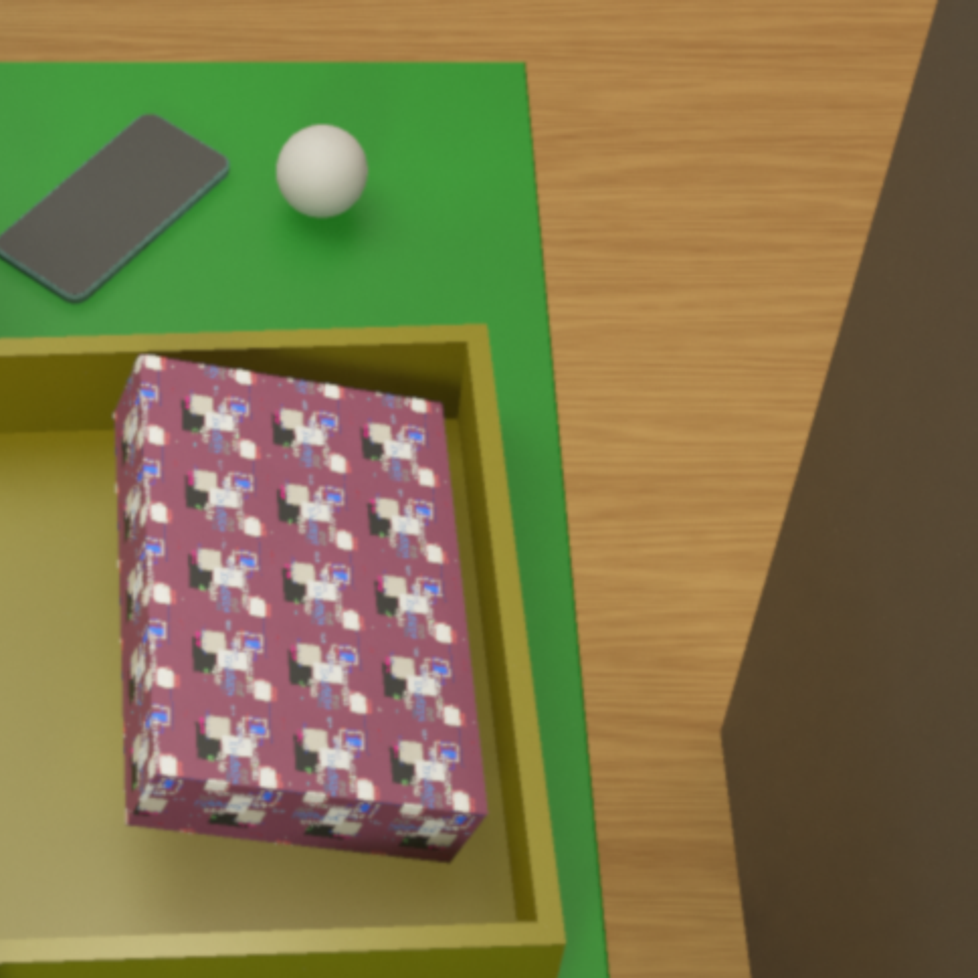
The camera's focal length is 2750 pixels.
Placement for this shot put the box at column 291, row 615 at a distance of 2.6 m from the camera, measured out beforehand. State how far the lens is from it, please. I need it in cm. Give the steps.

Depth = 260.0 cm (from the question)
So the depth is 260.0 cm.
